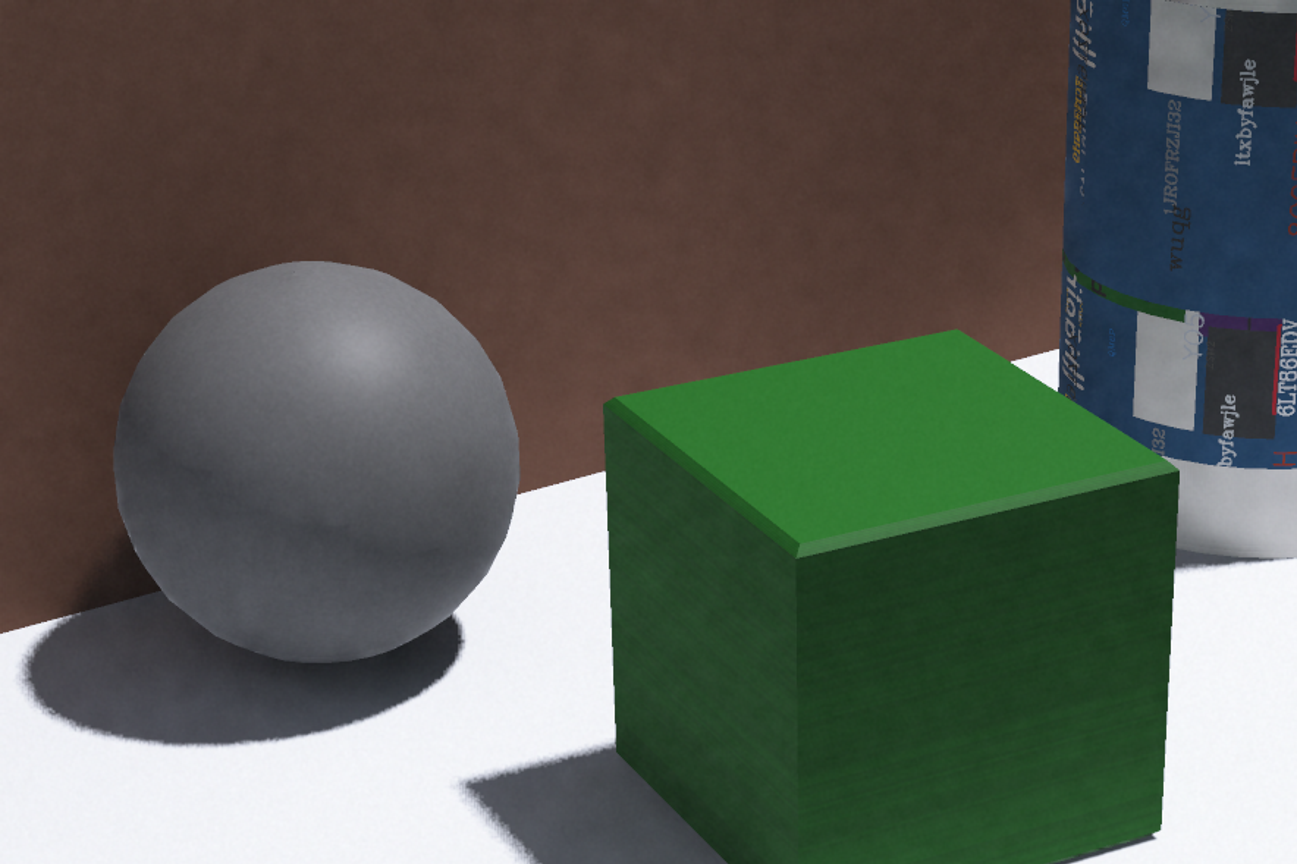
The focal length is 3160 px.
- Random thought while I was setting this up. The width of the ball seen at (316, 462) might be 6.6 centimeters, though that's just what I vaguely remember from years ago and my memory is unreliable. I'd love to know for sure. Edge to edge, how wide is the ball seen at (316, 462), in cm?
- 5.5 centimeters.
